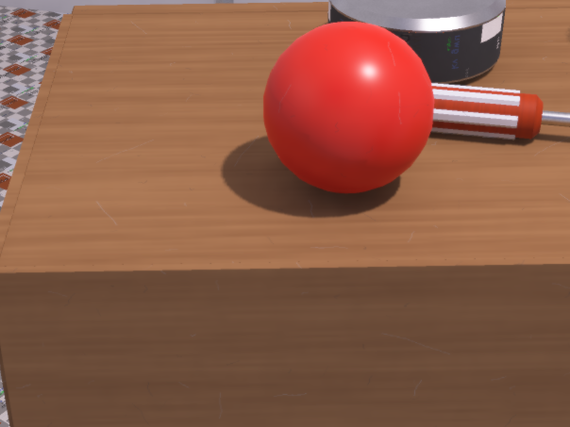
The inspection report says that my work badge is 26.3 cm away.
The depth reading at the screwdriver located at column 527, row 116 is 47.6 cm.
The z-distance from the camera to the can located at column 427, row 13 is 51.7 cm.
